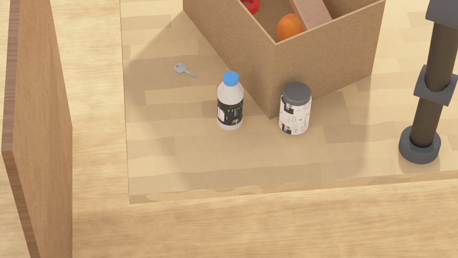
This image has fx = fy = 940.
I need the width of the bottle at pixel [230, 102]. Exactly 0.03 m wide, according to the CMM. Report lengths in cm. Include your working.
Actual span ≈ 3.0 cm (given)
There's nothing to calculate: the width is 3.0 cm.
